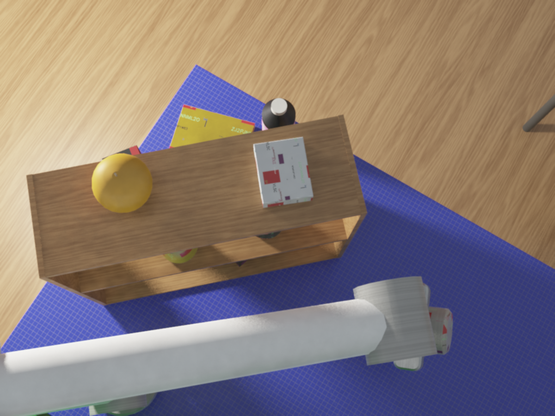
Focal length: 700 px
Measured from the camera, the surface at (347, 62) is 231.7 cm away.
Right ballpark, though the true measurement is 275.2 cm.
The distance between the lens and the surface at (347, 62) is 275.2 cm.
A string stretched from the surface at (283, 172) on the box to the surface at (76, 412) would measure 79.8 cm.
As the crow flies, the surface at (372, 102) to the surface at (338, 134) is 151 cm.
